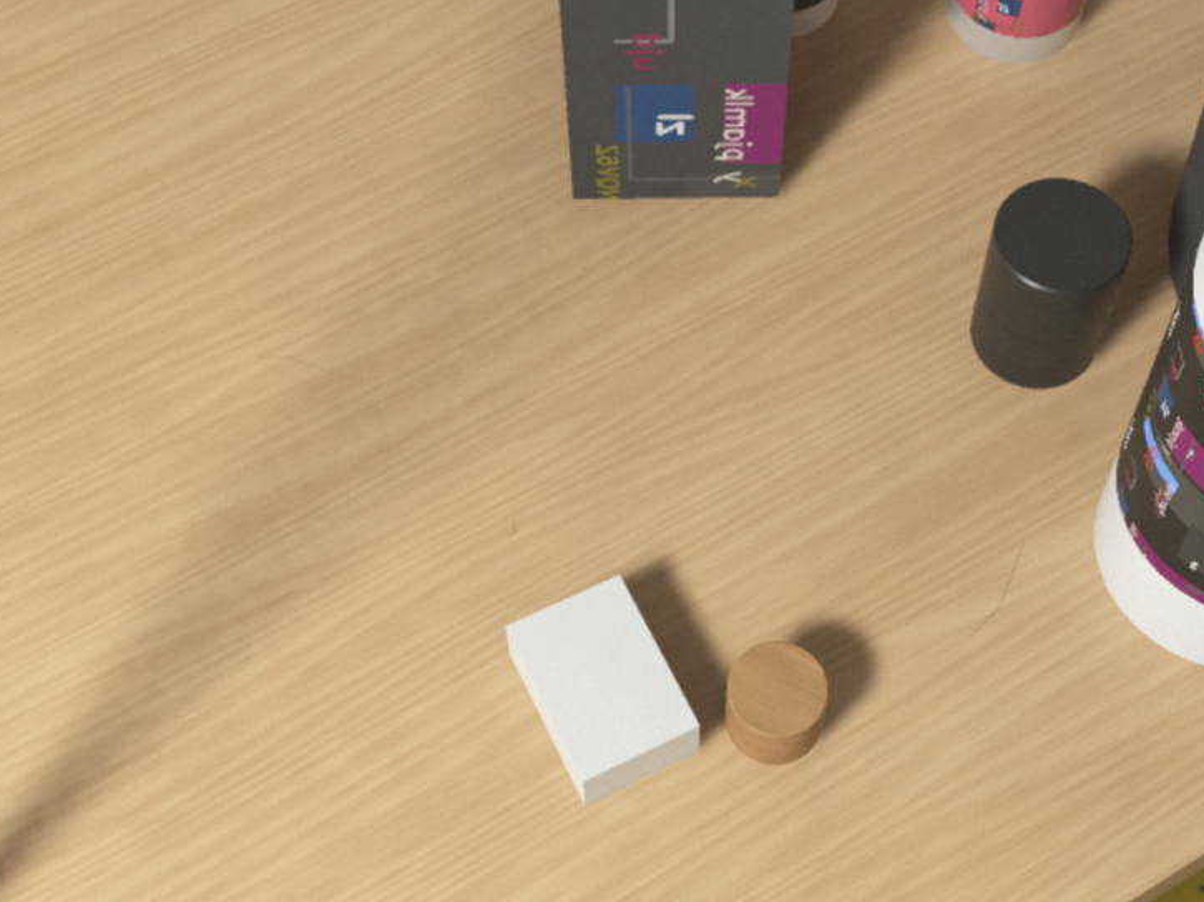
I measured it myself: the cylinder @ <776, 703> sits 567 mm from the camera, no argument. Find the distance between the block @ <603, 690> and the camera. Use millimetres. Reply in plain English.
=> The camera is 571 mm from the block @ <603, 690>.
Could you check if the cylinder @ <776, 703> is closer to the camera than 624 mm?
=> yes
